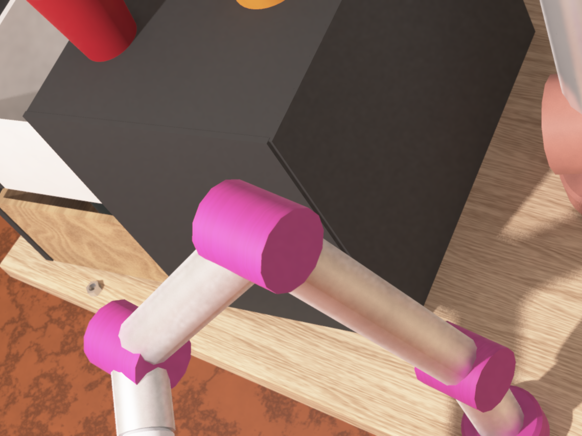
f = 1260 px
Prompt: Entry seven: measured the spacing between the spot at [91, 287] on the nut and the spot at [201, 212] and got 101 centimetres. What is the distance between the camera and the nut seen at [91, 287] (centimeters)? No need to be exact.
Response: 211 centimetres.

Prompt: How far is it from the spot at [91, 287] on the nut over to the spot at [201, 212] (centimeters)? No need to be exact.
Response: 101 centimetres.

